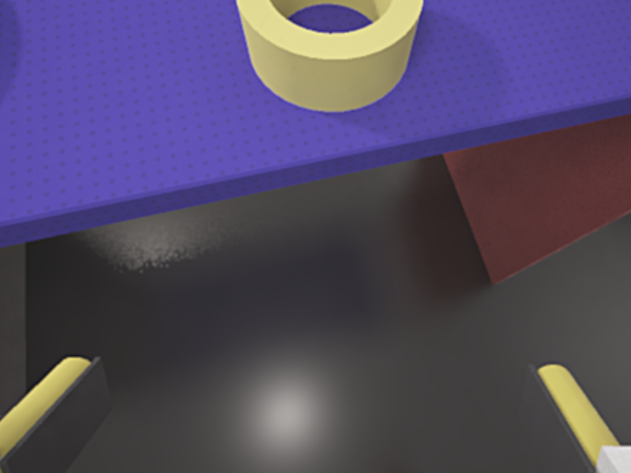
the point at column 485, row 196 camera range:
109 centimeters
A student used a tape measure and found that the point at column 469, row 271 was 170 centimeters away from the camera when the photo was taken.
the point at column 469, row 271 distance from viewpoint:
170 centimeters
